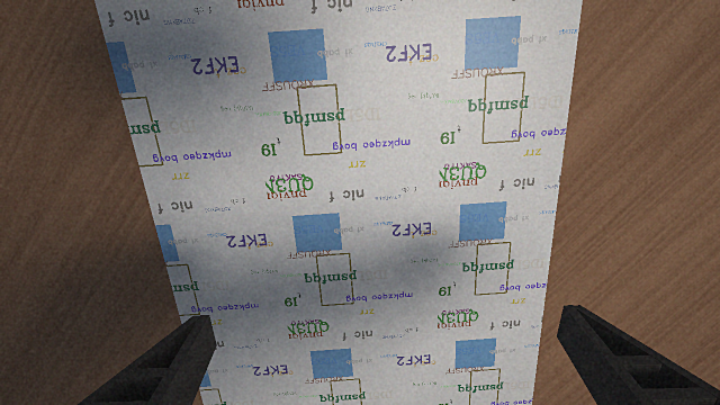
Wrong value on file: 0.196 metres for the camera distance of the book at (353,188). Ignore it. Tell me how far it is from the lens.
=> 0.14 metres
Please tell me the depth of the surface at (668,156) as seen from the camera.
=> 0.156 metres
